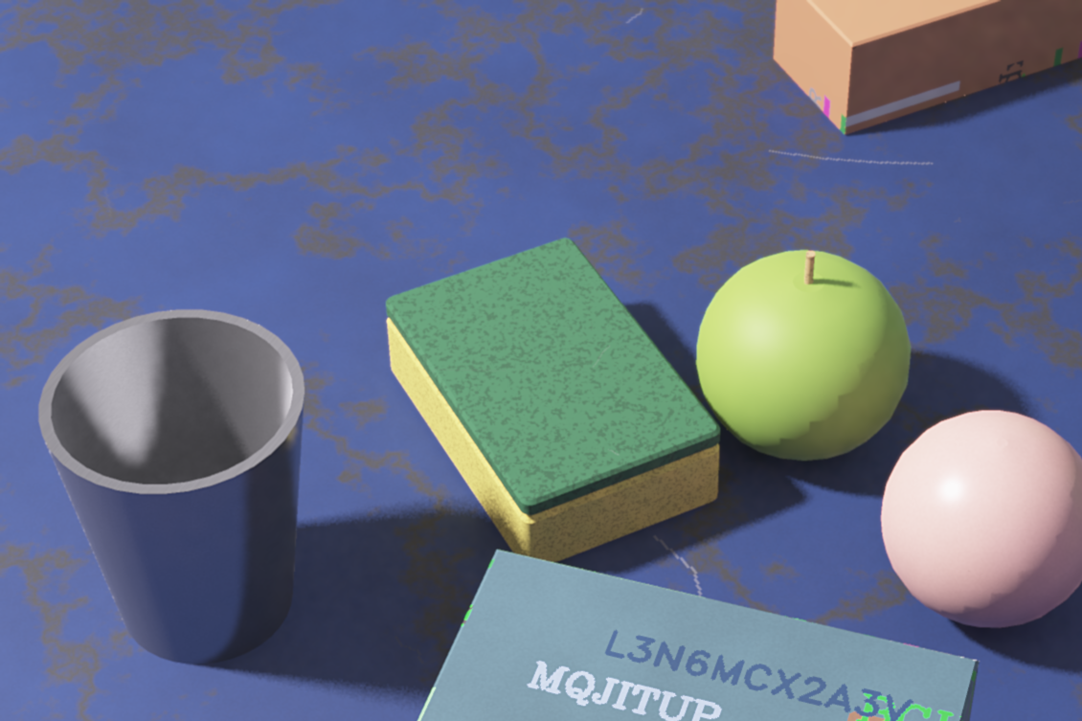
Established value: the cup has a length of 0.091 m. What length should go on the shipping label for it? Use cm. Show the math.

Physical span = 9.1 cm (as stated)
So the length is 9.1 cm.
